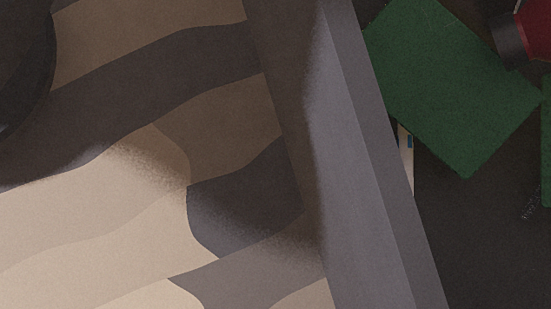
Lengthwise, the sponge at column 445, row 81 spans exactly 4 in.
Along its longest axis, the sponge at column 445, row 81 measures 4 in.
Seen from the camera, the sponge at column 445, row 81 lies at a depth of 29 in.
